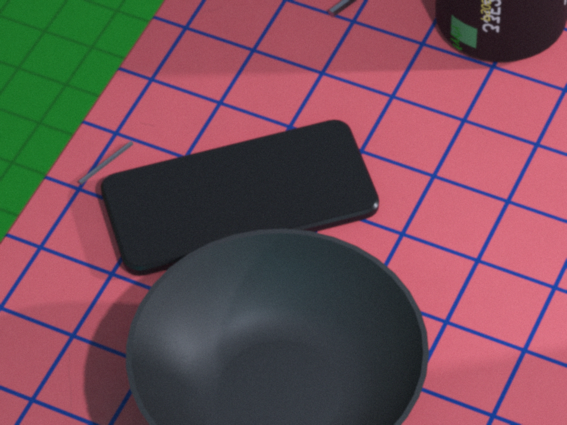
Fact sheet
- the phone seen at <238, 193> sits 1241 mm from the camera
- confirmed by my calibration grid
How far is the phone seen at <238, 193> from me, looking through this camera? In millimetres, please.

1241

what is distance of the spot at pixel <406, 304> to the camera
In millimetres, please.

1151

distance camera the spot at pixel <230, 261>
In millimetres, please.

1181

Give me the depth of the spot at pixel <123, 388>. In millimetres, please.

1173

